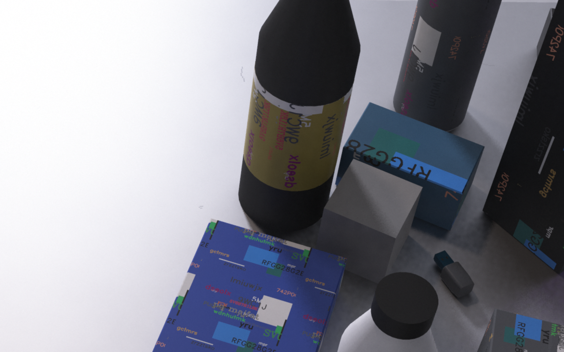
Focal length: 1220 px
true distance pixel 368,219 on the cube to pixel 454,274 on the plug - 70 mm
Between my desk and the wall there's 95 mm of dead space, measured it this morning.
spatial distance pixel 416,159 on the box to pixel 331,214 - 82 mm
